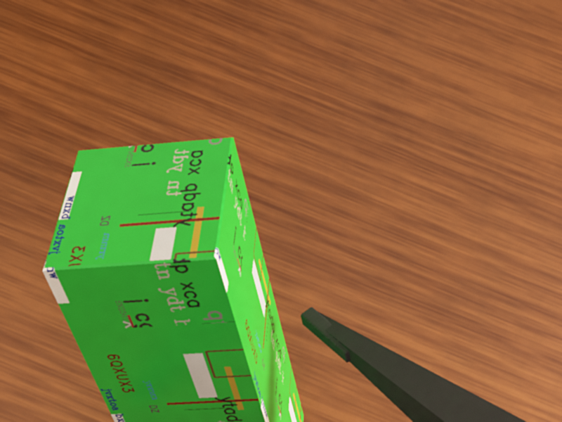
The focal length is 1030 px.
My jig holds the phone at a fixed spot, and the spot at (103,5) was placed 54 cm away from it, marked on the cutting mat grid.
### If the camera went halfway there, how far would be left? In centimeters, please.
27

